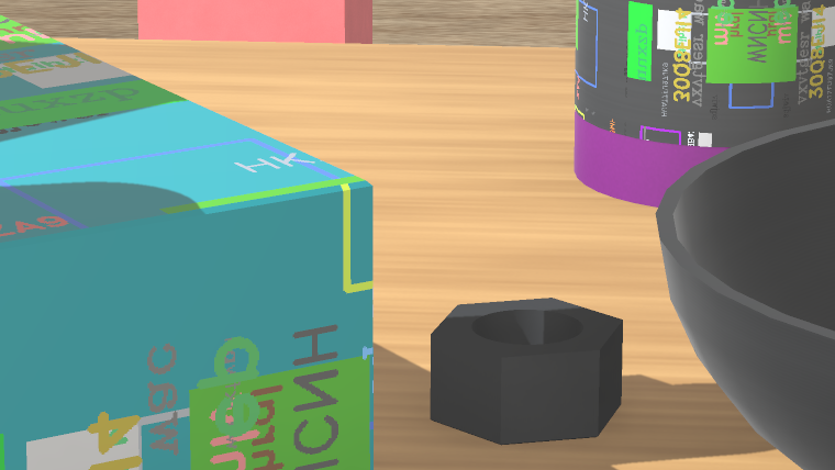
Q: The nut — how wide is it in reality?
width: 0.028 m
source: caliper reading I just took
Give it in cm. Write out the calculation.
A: True size = 2.8 cm, as given
Answer: 2.8 cm
